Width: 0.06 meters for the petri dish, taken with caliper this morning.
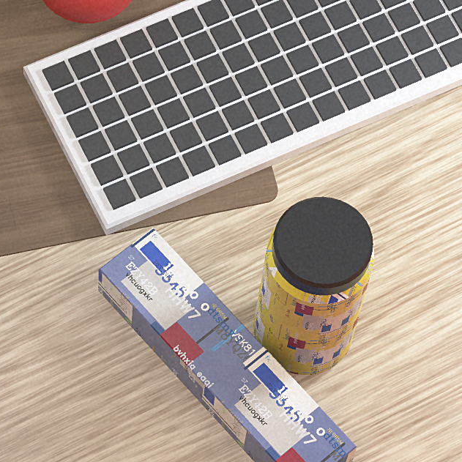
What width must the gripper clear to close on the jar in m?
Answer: approx. 0.06 meters
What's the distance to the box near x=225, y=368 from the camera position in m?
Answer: approx. 1.53 meters
